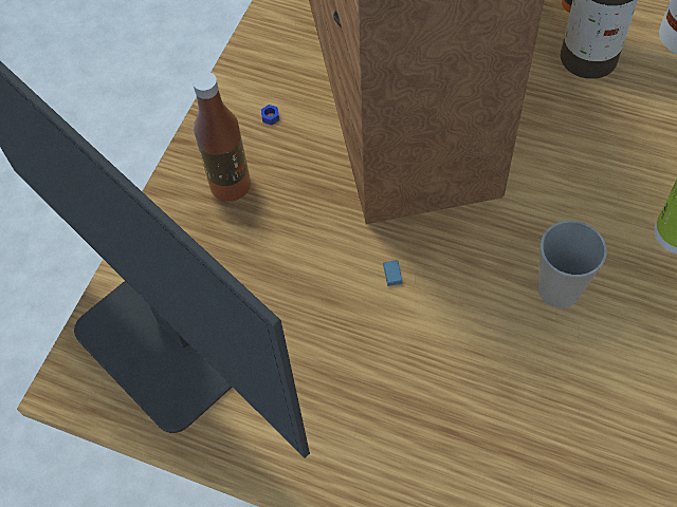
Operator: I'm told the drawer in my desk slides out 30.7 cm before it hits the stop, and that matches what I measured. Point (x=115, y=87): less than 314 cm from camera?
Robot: Yes
